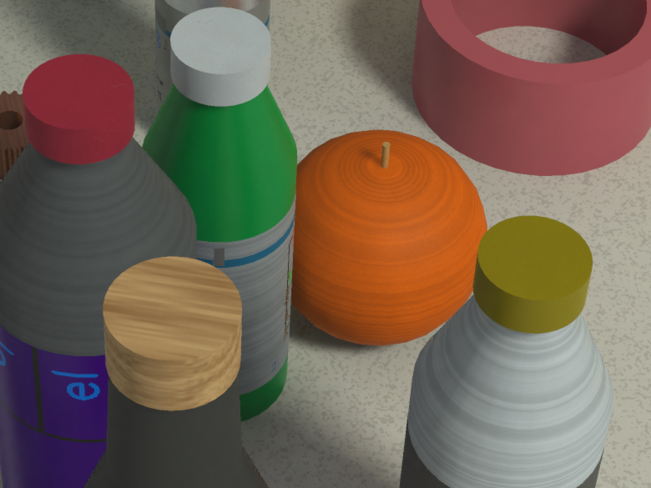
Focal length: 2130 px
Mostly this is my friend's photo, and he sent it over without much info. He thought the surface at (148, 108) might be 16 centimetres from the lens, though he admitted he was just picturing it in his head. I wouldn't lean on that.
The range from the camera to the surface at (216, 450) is 48 centimetres.
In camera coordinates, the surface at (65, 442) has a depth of 64 centimetres.
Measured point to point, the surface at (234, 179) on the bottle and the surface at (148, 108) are 19.5 centimetres apart.
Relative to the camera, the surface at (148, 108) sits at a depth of 83.9 centimetres.
